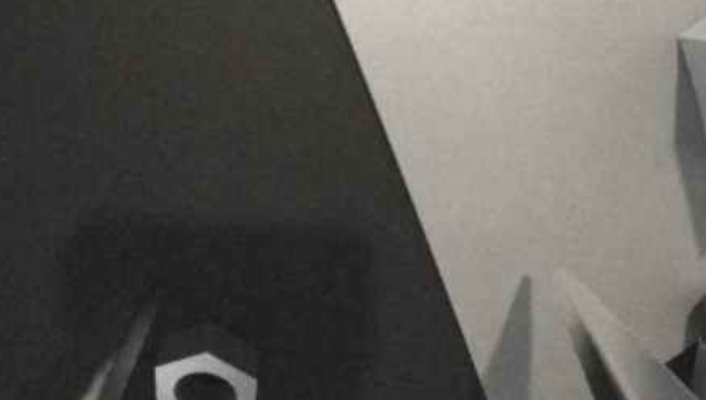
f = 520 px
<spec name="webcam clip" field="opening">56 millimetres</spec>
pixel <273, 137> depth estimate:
116 millimetres
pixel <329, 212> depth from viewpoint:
125 millimetres
